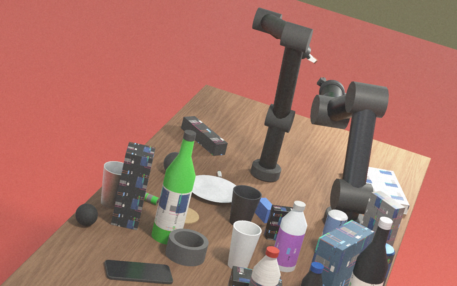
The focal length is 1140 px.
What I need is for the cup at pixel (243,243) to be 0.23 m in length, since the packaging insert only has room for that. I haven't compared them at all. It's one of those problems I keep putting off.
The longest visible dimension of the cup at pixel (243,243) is 0.12 m.
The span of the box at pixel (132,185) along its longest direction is 0.22 m.
